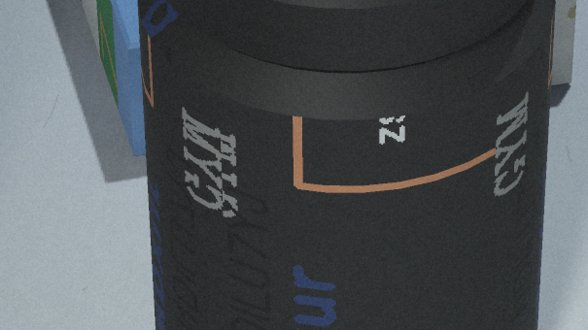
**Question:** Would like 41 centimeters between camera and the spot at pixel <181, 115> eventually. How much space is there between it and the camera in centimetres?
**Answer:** Approximately 44.3 centimeters.

